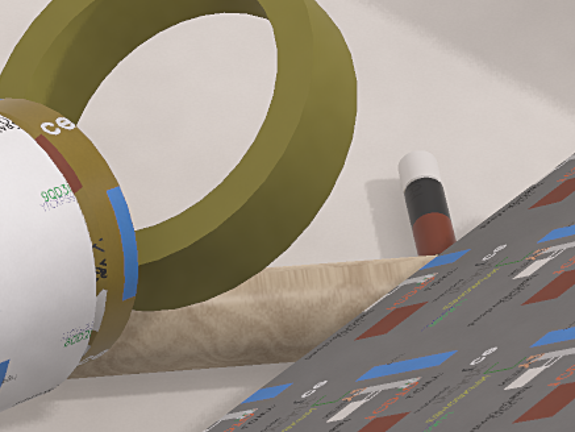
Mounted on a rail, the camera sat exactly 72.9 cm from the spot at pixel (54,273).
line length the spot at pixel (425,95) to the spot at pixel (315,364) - 14.6 cm
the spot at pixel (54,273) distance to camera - 72.9 cm
